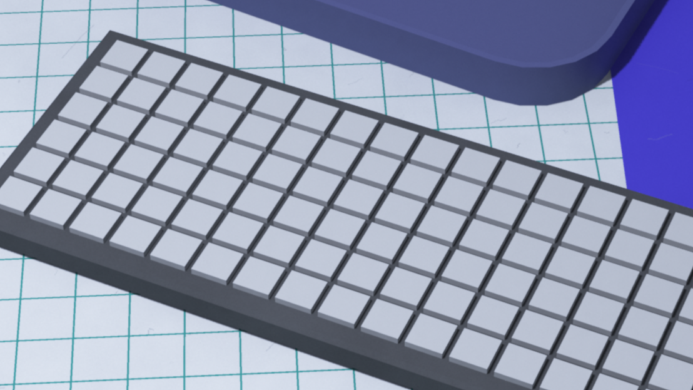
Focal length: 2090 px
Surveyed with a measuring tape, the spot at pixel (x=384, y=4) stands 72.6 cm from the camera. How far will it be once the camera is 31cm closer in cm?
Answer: 41.6cm
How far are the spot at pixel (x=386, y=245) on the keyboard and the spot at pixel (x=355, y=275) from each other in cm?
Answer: 1.5cm
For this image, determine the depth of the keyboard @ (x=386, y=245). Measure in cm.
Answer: 63.3cm
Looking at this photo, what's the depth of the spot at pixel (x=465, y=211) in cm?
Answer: 64.3cm
